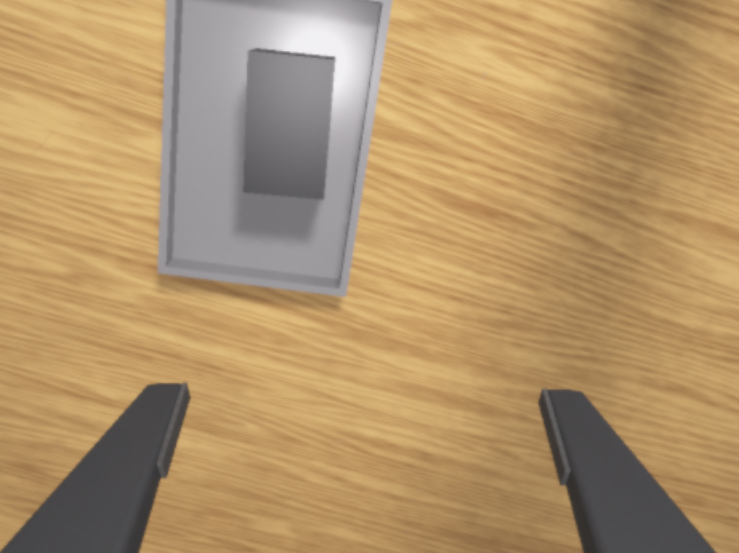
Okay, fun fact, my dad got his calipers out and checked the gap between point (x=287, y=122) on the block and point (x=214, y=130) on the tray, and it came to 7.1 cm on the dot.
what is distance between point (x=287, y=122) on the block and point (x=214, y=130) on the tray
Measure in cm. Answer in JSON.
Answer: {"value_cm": 7.1}
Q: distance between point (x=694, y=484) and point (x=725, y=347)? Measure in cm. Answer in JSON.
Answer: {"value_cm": 13.8}
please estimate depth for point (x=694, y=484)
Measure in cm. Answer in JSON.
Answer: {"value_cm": 55.7}
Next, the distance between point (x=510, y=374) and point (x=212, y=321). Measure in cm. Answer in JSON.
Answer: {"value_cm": 24.1}
